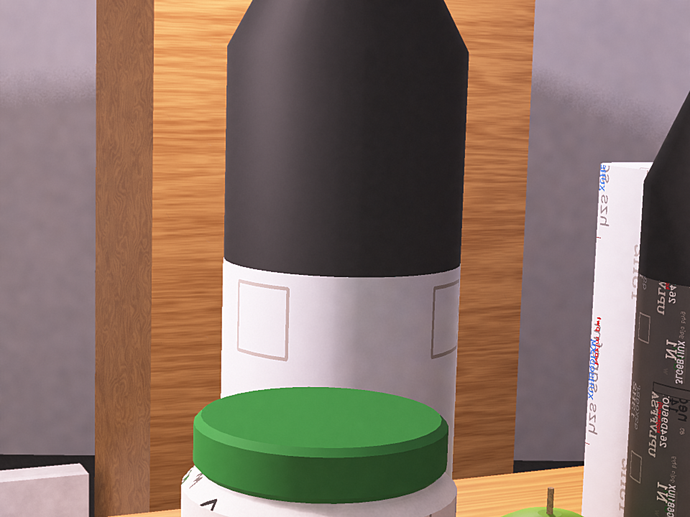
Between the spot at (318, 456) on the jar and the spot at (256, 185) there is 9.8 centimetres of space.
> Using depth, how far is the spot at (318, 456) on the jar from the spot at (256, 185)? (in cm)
9.8 centimetres
